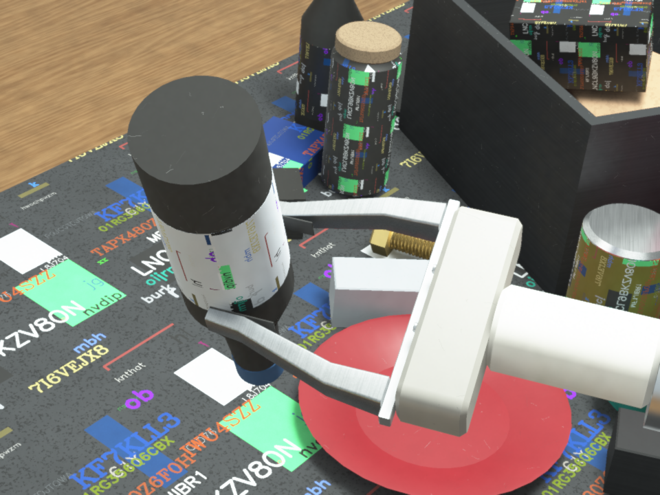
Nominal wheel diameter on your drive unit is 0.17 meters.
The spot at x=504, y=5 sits 1.266 meters from the camera.
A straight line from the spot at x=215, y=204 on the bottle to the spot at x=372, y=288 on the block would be 0.457 meters long.
